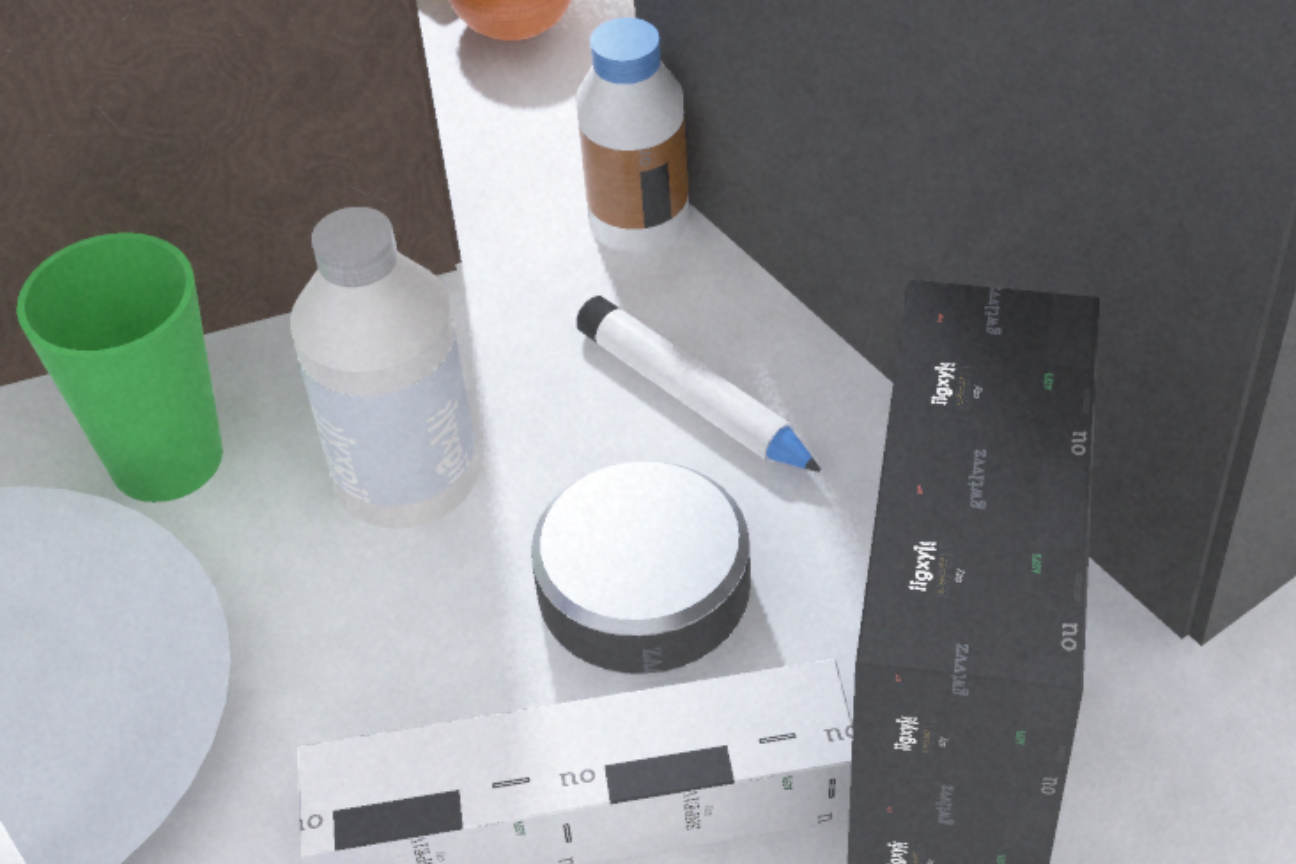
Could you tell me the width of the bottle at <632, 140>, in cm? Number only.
4.7
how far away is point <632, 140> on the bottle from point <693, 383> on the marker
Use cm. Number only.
11.4
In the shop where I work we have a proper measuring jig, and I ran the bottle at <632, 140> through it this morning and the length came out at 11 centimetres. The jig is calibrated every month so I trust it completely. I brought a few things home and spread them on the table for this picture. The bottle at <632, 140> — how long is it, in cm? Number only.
11
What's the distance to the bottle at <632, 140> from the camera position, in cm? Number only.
85.3
